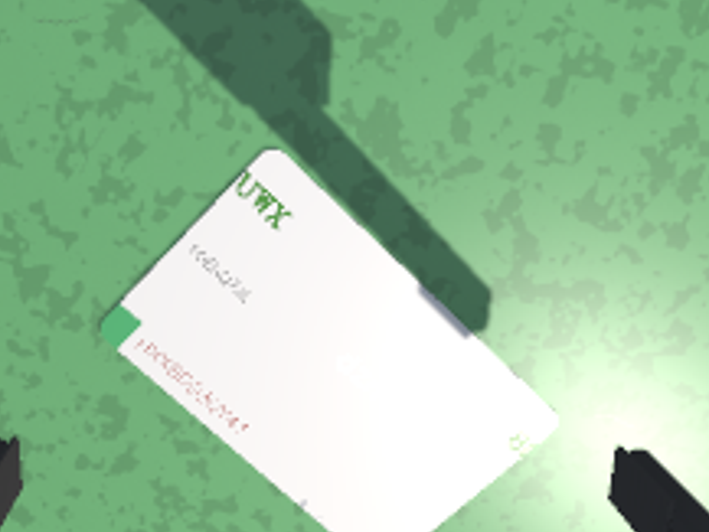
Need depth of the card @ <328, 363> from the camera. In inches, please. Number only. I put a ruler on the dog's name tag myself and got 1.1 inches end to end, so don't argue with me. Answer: 6.1
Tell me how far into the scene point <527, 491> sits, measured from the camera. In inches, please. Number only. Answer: 6.7
